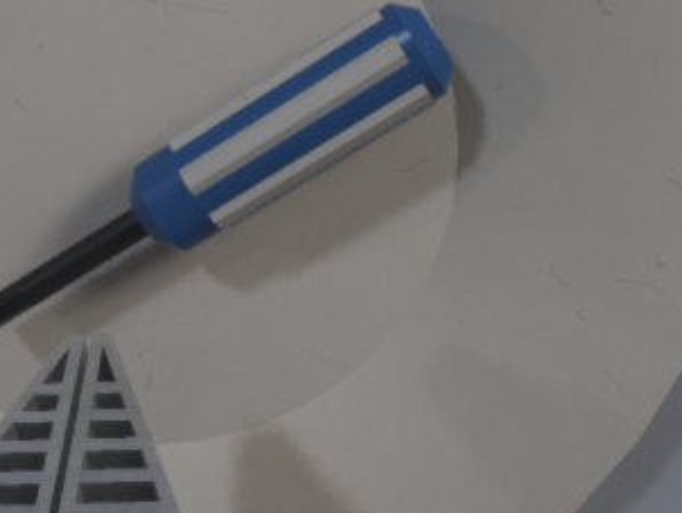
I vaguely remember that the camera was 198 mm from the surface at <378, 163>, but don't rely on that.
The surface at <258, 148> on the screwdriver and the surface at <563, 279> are 53 mm apart.
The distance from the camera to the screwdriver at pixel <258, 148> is 141 mm.
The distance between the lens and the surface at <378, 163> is 160 mm.
